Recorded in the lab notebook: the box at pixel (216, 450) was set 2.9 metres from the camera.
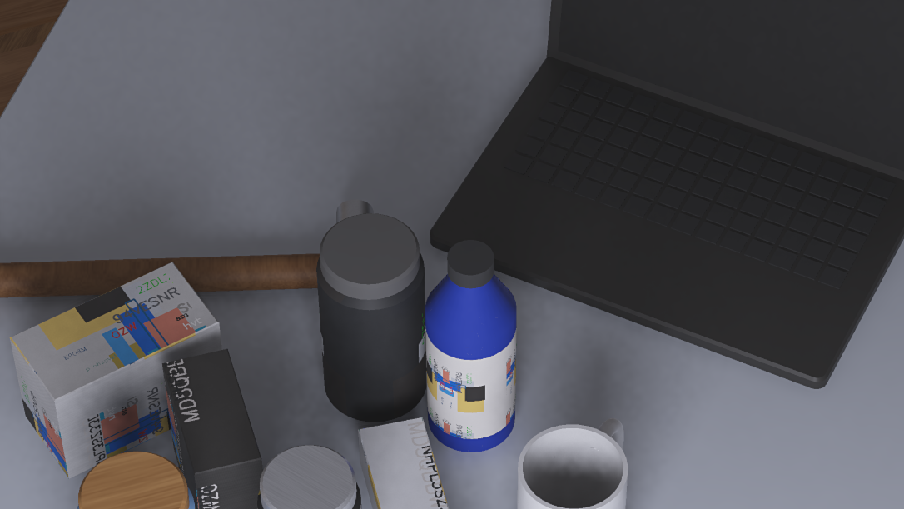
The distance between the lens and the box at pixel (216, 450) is 2.9 metres.
